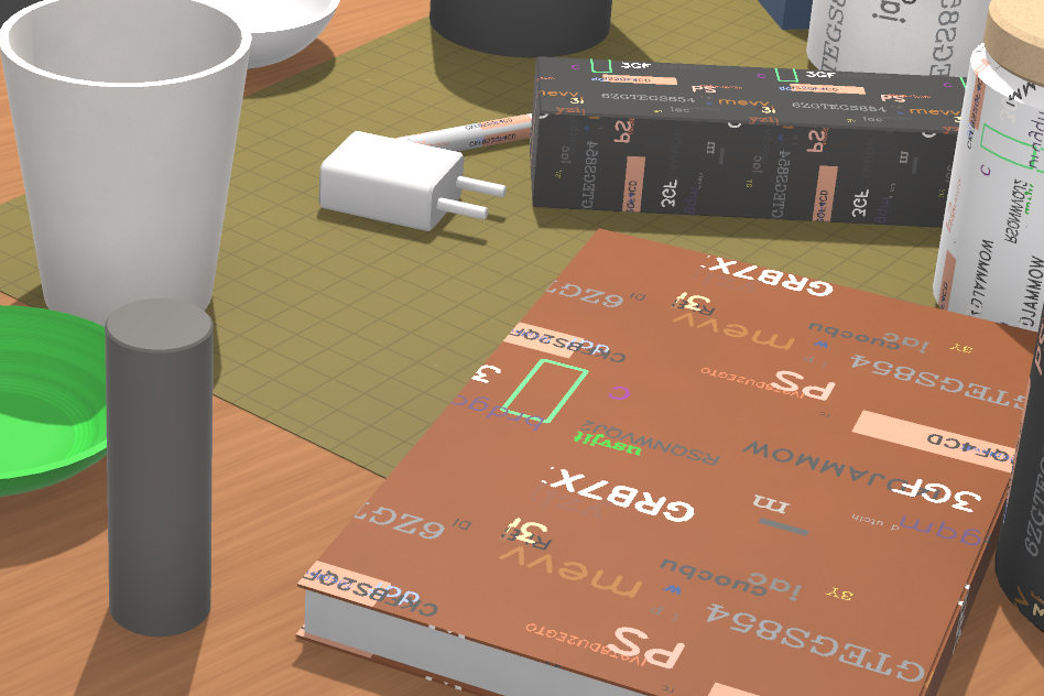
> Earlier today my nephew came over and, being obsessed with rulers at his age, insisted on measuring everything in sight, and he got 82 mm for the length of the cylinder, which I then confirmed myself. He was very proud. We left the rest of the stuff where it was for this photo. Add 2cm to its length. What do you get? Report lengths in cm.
10.2cm.
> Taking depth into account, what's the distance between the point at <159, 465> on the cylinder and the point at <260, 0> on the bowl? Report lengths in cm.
38cm.
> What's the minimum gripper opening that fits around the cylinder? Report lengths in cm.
2.4cm.
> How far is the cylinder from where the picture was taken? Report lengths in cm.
54.3cm.
